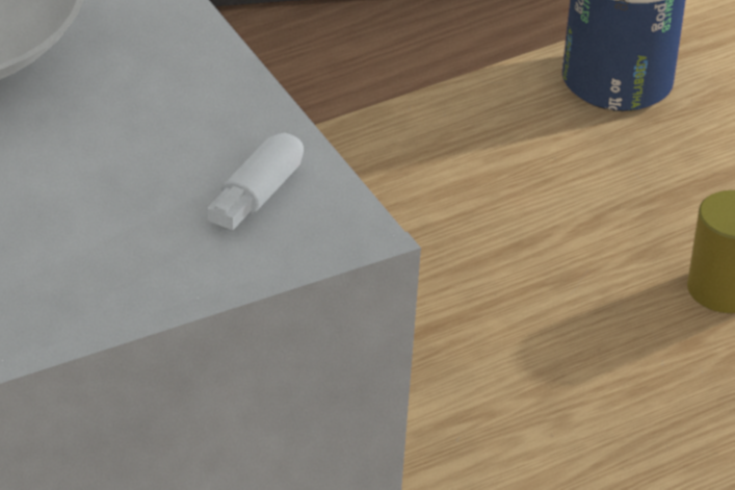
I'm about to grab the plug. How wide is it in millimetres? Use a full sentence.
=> For the plug, the width is 16 mm.
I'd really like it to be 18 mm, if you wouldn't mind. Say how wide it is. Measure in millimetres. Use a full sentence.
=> Edge to edge, the plug spans 16 mm.
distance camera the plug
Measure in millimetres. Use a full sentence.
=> In camera coordinates, the plug has a depth of 1146 mm.
